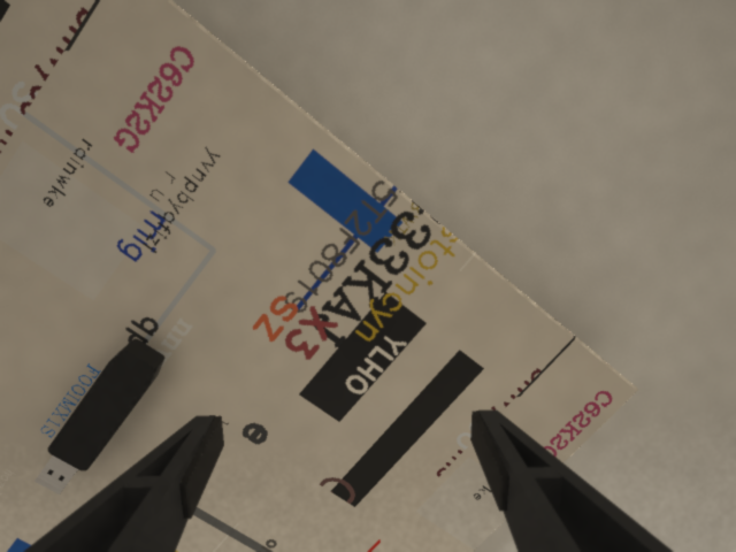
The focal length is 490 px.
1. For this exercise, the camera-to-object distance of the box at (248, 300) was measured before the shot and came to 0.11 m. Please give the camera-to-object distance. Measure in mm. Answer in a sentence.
The depth is 110 mm.
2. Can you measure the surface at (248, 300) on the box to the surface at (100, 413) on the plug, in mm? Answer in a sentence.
I get 40 mm.
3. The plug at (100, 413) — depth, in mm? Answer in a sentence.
It's 107 mm away.
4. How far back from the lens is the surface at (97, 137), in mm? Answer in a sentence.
It's 99 mm away.
